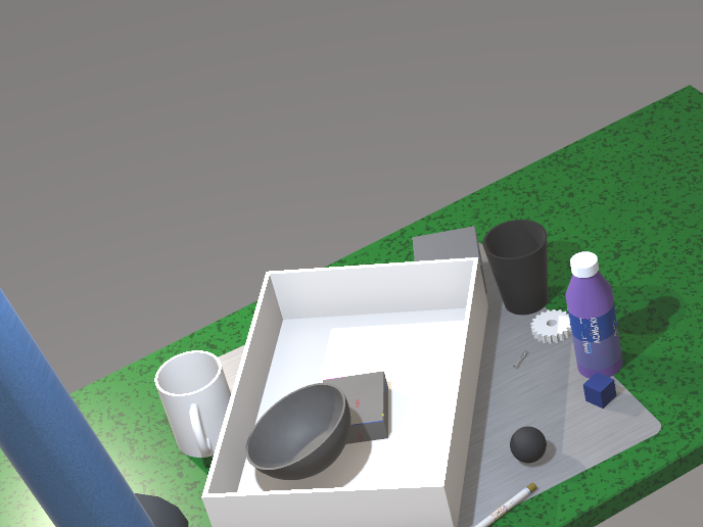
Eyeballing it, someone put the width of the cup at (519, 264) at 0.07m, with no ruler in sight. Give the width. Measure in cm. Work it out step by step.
Distance from the camera ≈ 218.9 cm
Opposite edges: (490, 267), (547, 267)
Span in the image = 547 - 490 = 57 px
Focal length ≈ 1870 px
Actual span = distance from the camera · span in the image / focal length = 218.9 · 57 / 1870 = 6.7 cm
